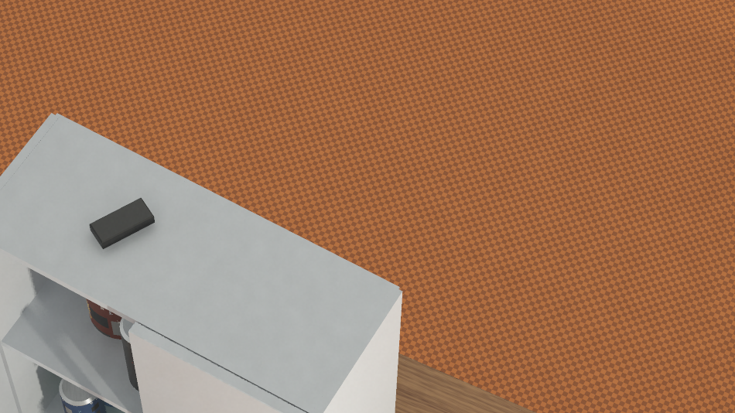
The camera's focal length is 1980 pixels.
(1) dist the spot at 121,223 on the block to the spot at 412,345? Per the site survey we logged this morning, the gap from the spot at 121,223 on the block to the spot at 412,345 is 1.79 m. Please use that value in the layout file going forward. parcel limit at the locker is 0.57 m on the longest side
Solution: 1.79 m
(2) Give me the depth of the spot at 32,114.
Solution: 4.57 m
